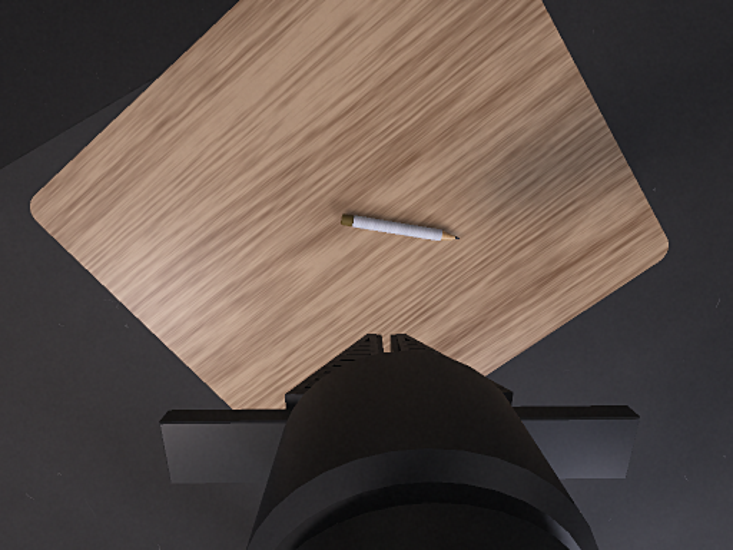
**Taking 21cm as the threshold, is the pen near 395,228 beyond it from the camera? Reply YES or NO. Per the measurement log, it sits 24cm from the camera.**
YES

